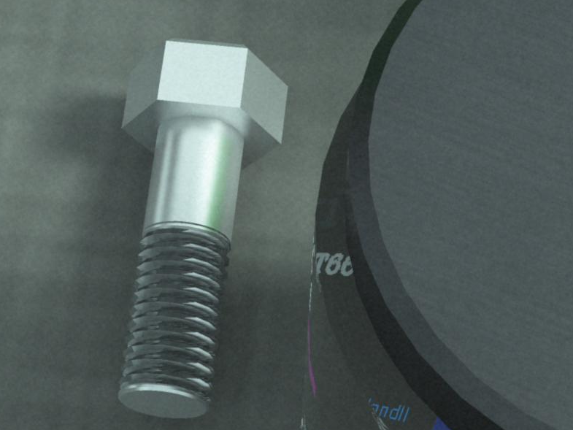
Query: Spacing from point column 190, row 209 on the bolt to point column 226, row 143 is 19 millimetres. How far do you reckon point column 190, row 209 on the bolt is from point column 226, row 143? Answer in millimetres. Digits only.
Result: 19
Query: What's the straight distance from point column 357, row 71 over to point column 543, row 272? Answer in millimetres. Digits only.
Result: 194
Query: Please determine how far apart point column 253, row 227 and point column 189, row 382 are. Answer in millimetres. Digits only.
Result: 52
